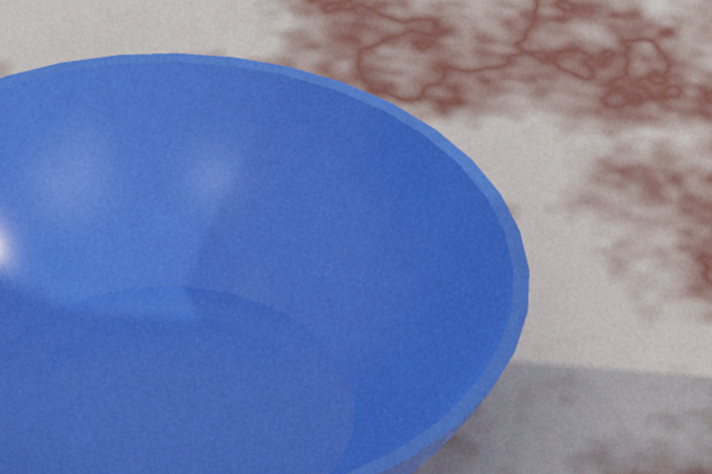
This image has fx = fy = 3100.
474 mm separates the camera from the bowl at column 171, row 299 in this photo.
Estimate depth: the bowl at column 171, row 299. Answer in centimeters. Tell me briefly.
The stated value is 47.4 centimetres.
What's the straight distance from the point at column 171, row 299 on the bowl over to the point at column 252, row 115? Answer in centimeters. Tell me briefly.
3.1 centimetres
